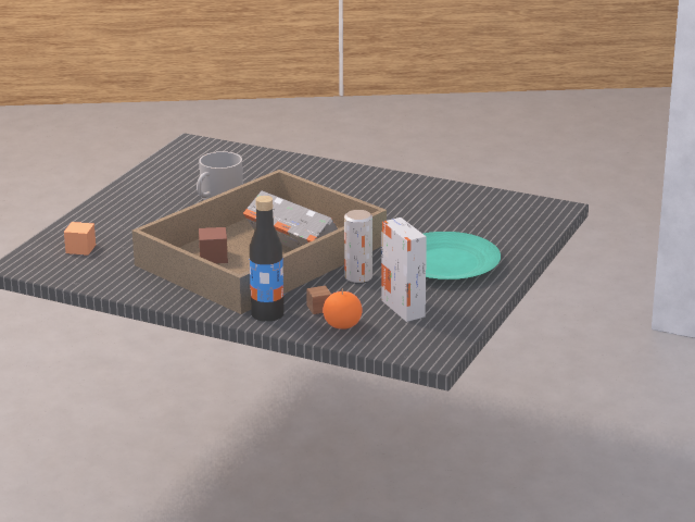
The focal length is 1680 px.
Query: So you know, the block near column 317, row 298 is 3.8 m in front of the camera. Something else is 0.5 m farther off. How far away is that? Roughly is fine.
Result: 4.3 m
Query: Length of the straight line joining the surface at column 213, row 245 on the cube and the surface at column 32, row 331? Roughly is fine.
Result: 1.5 m
